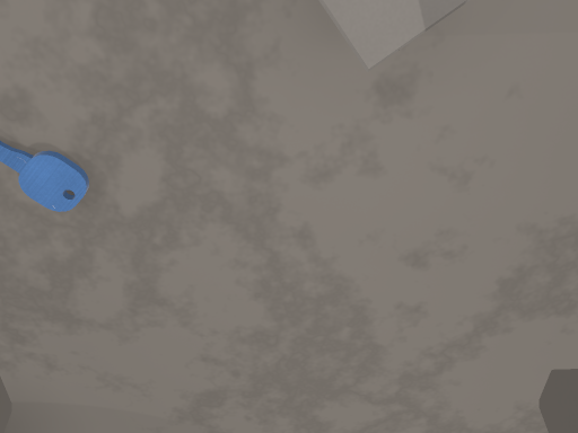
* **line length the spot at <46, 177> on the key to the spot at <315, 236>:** 94 mm
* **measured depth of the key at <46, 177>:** 165 mm
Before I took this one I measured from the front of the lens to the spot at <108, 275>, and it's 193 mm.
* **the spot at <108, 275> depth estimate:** 193 mm
